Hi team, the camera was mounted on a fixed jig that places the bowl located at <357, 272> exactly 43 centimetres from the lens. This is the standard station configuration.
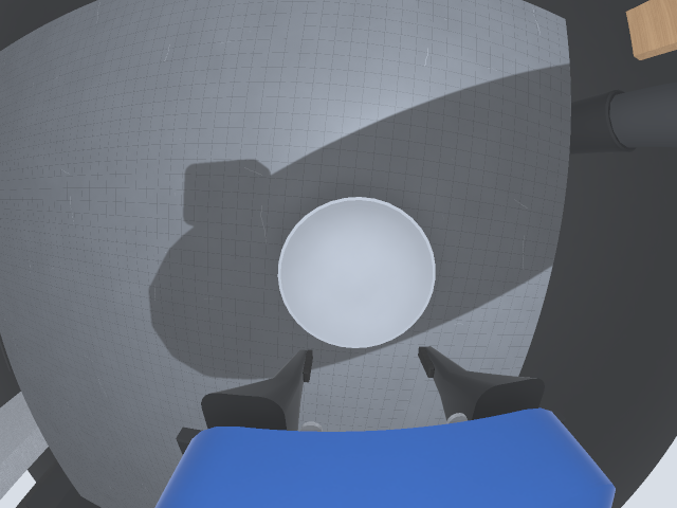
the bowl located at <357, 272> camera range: 43 centimetres
